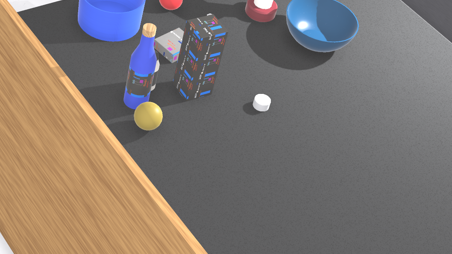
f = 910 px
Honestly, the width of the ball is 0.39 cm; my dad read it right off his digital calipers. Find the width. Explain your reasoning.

0.39 cm can't be right, so I'll go by the picture.
Distance from the camera ≈ 209.8 cm
Edges: (138, 126), (158, 105)
Apparent span = sqrt((158 - 138)^2 + (126 - 105)^2) = 29 px
Actual span = distance from the camera * apparent span / focal length = 209.8 * 29 / 910 = 6.7 cm
